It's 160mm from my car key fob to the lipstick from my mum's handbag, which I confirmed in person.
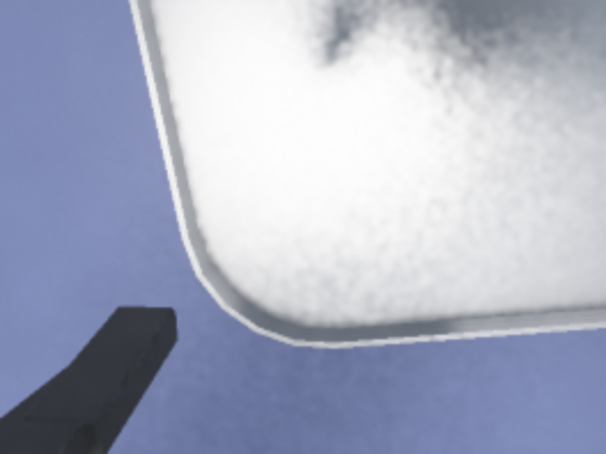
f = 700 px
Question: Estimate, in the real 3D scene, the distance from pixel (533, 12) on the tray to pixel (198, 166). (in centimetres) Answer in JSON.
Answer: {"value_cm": 12}

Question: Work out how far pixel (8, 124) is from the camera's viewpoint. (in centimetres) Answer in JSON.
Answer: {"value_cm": 25.2}

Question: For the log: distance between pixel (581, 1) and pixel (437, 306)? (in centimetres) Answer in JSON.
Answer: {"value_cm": 11.3}

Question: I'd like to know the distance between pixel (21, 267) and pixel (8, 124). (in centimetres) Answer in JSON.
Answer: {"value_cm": 5.3}

